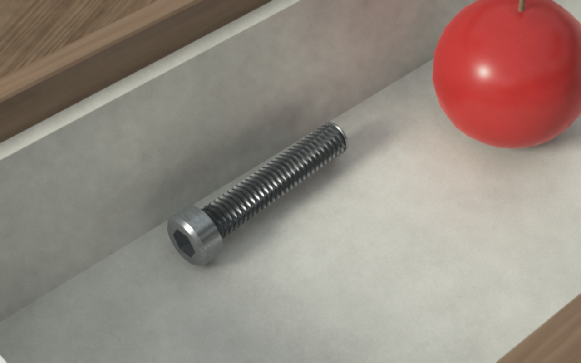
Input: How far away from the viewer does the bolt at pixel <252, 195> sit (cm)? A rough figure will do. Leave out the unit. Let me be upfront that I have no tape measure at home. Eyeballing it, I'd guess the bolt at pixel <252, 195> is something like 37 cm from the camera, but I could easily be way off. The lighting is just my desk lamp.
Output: 48
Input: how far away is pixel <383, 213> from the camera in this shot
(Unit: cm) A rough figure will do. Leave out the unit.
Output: 49
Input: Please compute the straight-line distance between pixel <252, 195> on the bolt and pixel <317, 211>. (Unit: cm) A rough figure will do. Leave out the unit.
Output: 3
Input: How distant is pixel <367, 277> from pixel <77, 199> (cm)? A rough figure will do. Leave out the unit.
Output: 12
